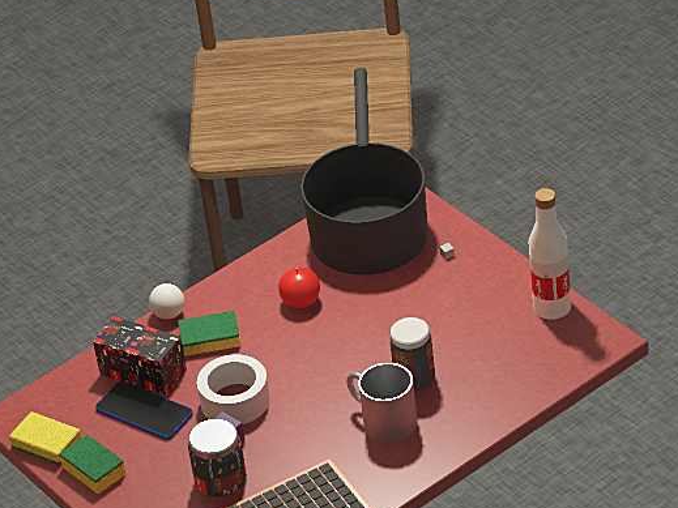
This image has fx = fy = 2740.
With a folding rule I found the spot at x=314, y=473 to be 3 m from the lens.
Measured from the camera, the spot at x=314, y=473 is 3 m away.
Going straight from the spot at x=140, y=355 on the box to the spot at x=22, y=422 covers 0.15 m.
